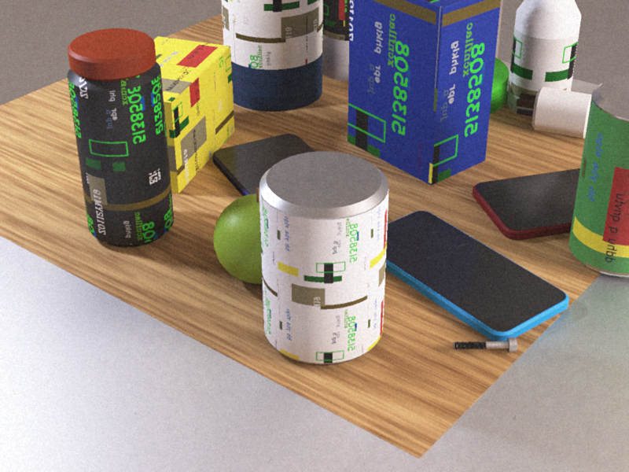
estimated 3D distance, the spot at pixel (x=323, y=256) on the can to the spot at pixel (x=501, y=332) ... 0.13 metres.
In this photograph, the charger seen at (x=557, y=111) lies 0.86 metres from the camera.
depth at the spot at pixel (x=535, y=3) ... 0.87 metres.
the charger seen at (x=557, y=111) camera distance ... 0.86 metres.
